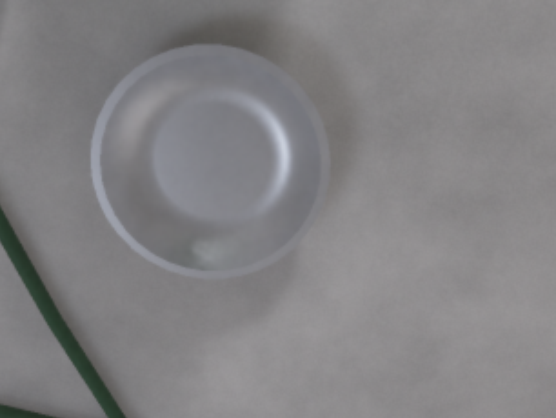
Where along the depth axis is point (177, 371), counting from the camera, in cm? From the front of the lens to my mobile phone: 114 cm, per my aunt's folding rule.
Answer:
roughly 24.9 cm
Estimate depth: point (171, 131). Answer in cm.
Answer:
roughly 21.4 cm
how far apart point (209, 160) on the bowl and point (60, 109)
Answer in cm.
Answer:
roughly 5.2 cm
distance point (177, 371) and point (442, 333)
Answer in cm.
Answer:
roughly 10.6 cm
